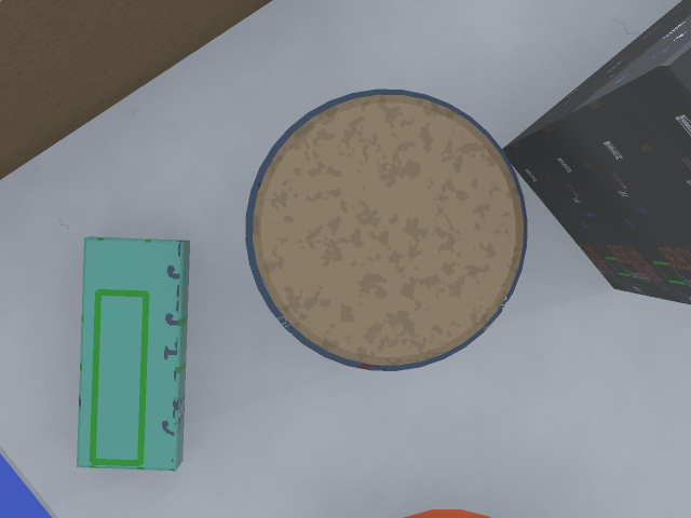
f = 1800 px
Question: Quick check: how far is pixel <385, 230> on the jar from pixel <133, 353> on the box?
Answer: 0.15 metres.

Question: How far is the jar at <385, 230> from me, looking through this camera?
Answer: 0.415 metres.

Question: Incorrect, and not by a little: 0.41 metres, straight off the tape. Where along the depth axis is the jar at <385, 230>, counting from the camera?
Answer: 0.41 metres.

